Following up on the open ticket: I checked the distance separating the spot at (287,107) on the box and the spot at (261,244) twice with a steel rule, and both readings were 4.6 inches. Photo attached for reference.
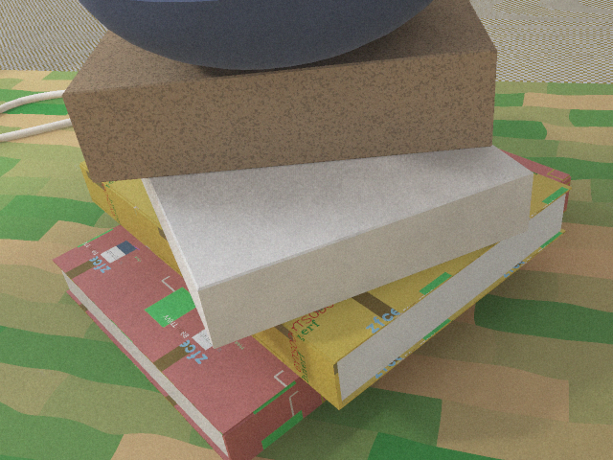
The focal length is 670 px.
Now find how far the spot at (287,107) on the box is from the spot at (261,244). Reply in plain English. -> From what you told me, 4.6 inches.
